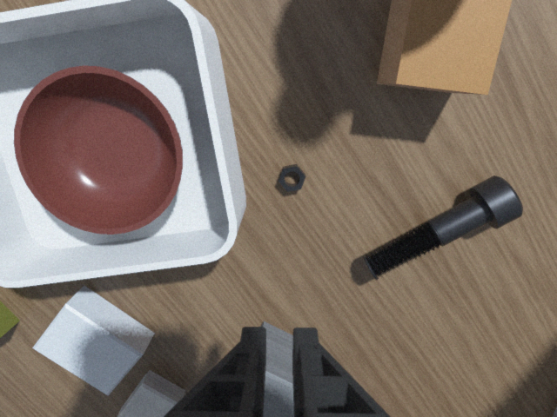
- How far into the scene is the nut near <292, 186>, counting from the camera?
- 21.9 cm
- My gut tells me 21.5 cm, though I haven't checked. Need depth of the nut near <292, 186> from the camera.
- 21.9 cm
